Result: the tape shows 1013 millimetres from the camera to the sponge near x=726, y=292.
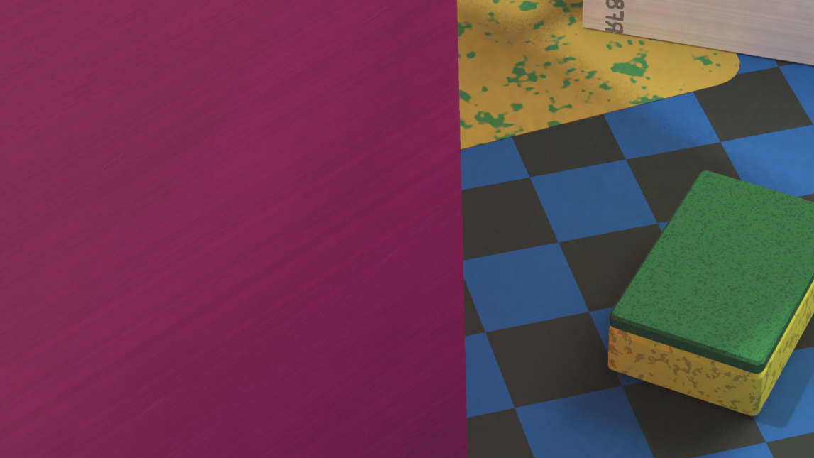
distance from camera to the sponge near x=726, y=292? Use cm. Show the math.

Distance ≈ 101.3 cm (as stated)
No estimate is needed, so the answer is 101.3 cm.
